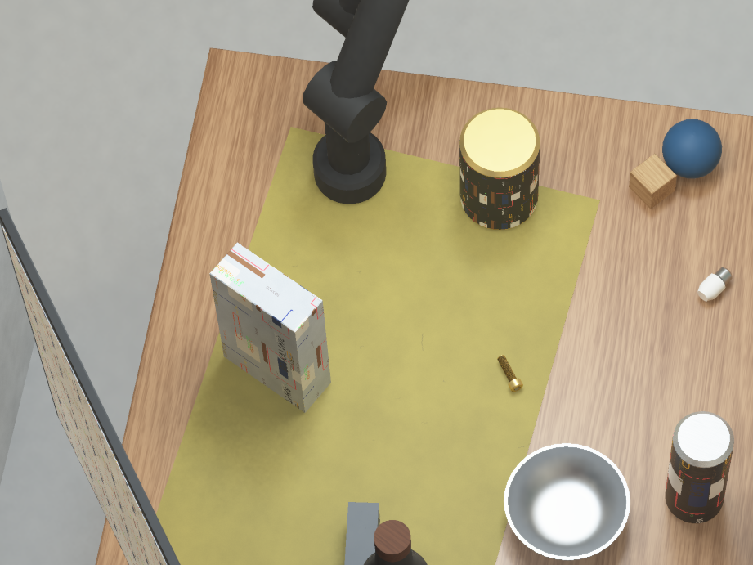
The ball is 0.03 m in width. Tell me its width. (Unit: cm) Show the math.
Actual span ≈ 3.0 cm, as given
No estimate is needed, so the answer is 3.0 cm.
